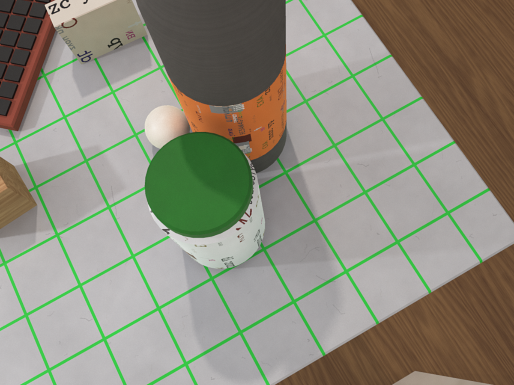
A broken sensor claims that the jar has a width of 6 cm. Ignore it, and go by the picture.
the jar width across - 7.8 cm
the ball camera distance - 49 cm
